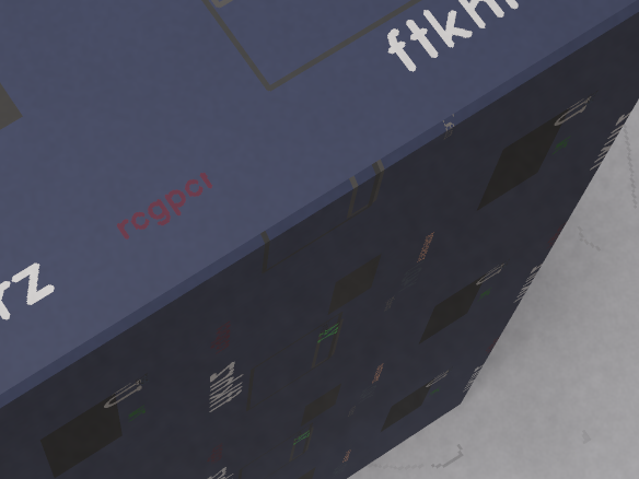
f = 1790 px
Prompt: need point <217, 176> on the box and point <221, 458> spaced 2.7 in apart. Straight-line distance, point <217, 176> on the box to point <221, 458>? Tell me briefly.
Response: ~3.2 in

